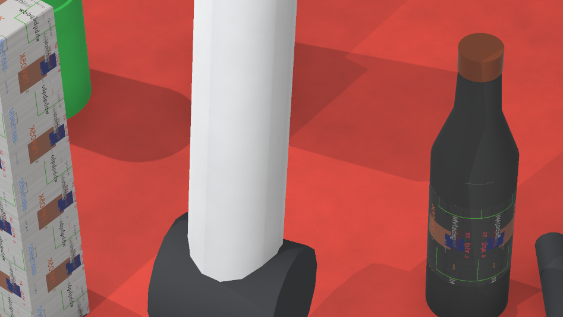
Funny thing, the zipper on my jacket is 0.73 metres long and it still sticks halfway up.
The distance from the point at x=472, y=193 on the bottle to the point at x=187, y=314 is 0.2 metres.
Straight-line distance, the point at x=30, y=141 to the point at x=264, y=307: 0.2 metres.
